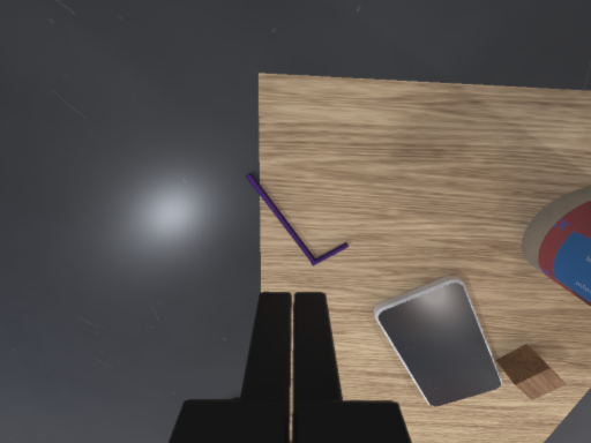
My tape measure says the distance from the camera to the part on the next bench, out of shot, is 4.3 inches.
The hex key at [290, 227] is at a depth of 7.2 inches.
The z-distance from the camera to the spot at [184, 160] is 6.6 inches.
